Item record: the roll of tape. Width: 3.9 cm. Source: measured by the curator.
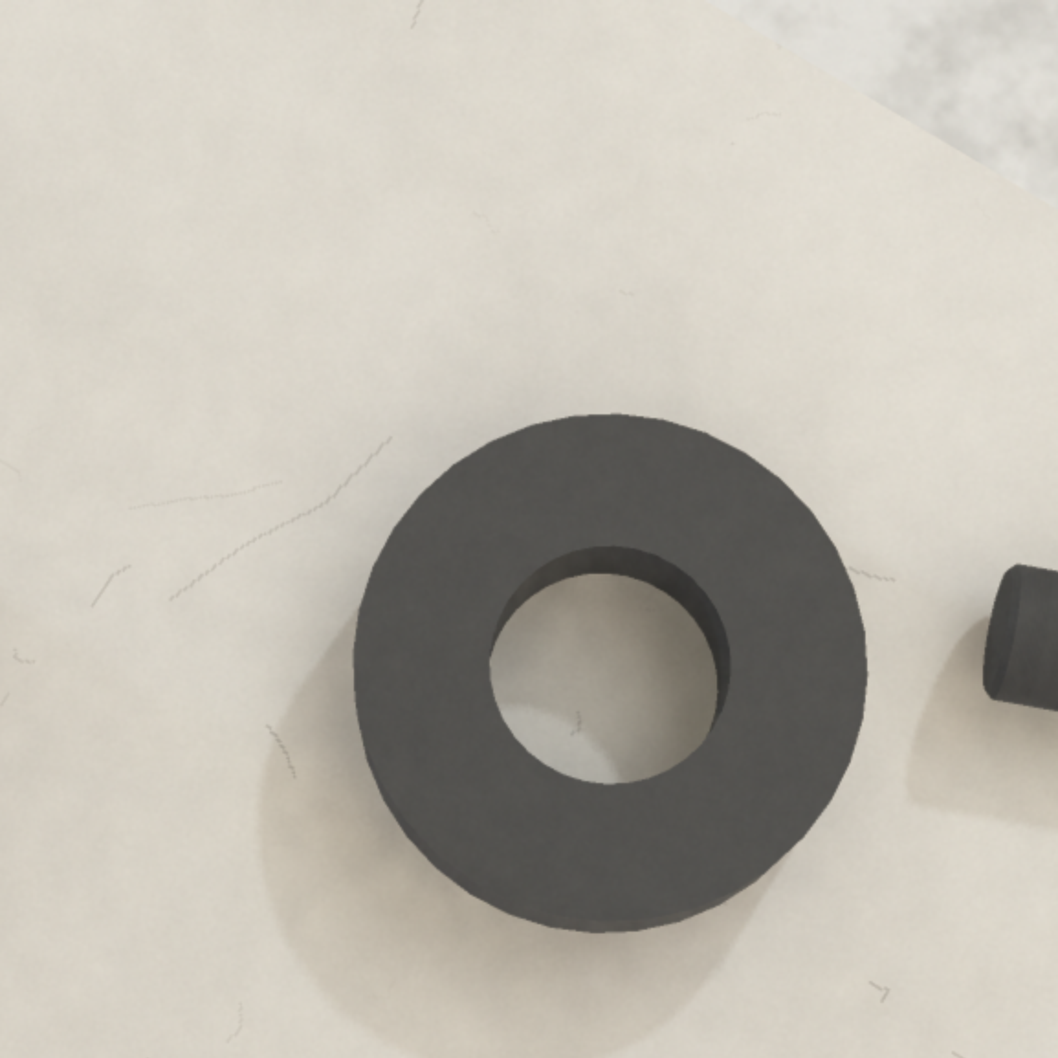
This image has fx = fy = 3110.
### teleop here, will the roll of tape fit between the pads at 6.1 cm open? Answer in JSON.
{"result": true}

